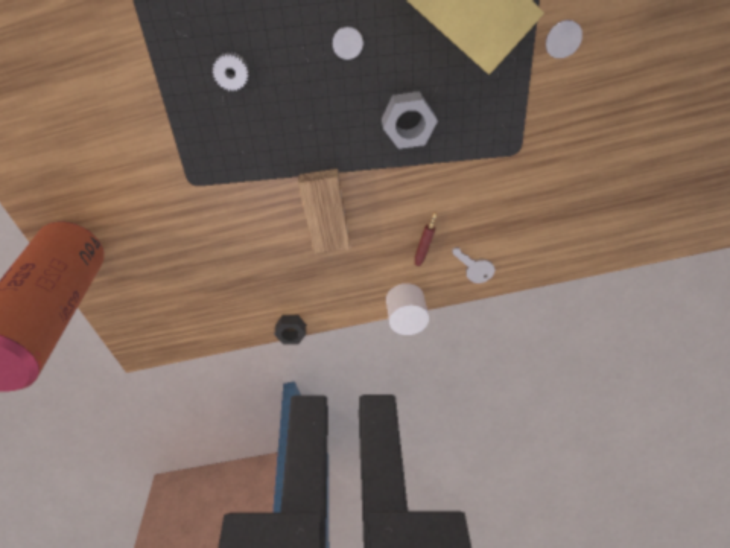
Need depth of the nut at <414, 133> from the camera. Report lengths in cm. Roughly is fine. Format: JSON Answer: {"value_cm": 38}
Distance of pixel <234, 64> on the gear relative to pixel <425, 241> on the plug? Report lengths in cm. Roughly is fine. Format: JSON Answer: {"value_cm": 20}
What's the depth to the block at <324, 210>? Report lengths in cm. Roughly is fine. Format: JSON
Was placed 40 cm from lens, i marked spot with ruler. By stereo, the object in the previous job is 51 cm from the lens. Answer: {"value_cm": 40}
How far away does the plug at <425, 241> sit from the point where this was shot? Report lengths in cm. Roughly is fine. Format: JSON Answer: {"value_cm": 43}
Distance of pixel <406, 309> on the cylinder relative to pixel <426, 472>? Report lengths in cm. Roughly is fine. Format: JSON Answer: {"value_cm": 205}
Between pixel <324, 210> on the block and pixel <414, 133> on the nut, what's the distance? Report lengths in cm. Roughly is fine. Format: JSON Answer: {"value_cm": 9}
